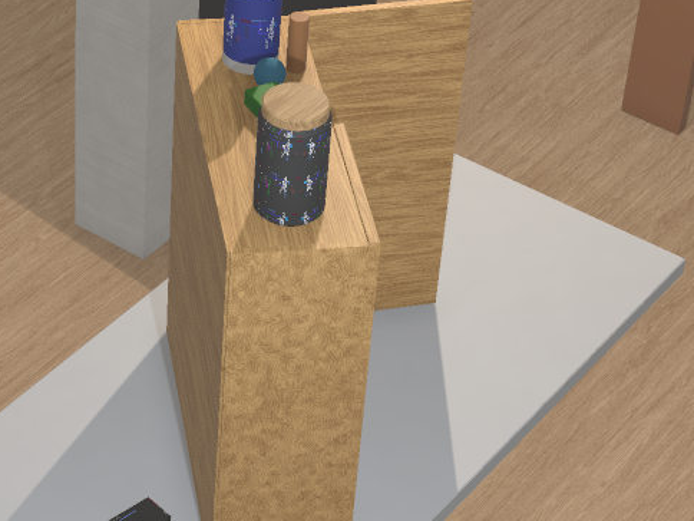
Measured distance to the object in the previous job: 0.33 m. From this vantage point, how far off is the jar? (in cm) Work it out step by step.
Real size ≈ 8.3 cm
Edges: (255, 151), (329, 157)
Apparent size = √((329 - 255)² + (157 - 151)²) = 74 px
Focal length ≈ 2350 px
Depth = focal length × real size / apparent size = 2350 × 8.3 / 74 = 263.6 cm
